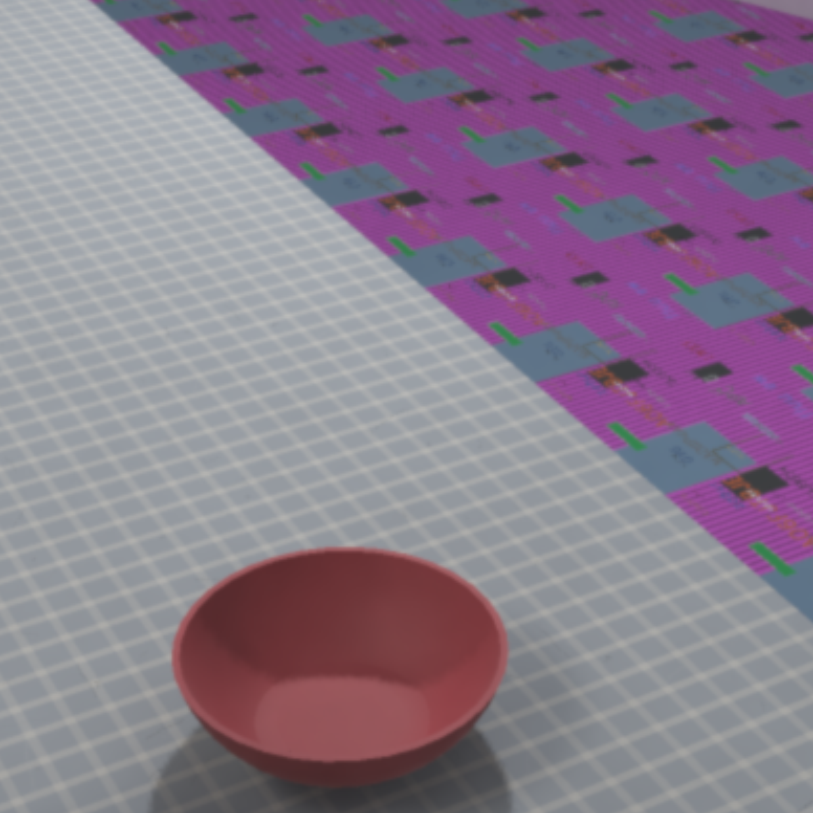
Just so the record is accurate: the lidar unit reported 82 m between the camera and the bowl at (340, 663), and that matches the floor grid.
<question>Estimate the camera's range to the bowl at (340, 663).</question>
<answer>I think there's been a mix-up: it looks like 82 cm, not 82 m.</answer>
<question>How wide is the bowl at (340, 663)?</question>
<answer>The bowl at (340, 663): about 12.9 cm.</answer>
